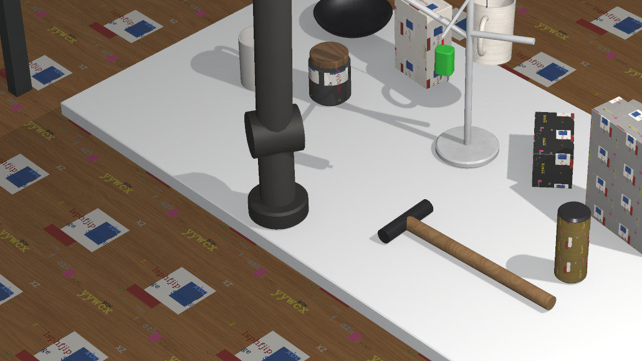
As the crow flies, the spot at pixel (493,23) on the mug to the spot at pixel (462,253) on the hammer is 0.44 metres.
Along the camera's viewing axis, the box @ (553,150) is 3.37 metres out.
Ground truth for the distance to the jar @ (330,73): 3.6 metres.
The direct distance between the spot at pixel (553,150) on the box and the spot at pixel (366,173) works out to 0.33 metres.
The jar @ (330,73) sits 3.6 metres from the camera.
